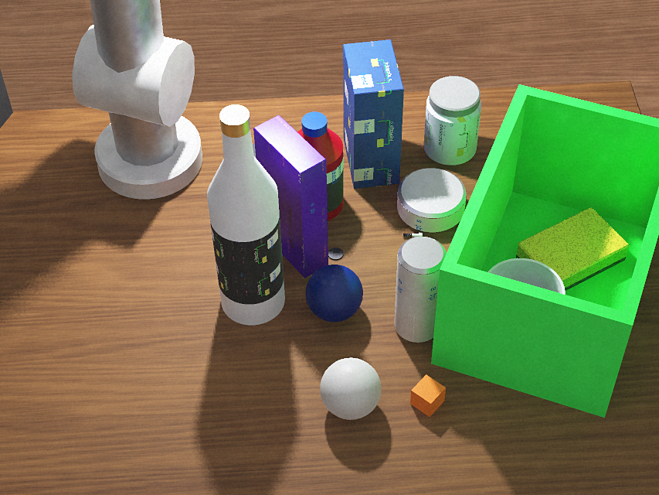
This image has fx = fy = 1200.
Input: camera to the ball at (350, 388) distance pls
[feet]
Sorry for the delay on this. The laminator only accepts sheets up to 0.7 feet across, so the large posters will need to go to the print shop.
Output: 4.2
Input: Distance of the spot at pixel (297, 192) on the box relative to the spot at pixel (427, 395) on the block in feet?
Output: 0.9
